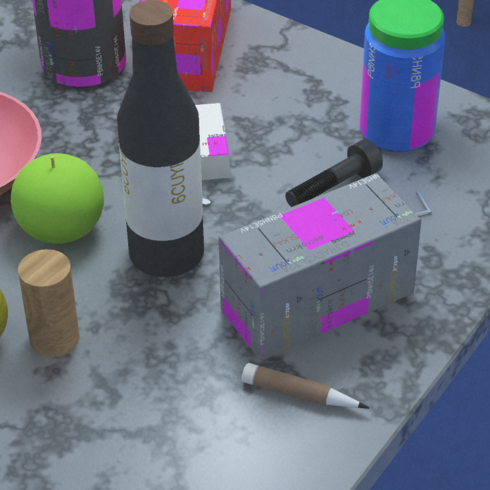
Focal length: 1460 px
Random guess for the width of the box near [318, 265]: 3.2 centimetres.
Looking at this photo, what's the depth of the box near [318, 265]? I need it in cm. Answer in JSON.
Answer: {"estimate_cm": 104.8}
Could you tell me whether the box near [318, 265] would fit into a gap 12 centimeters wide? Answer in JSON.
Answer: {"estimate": true}
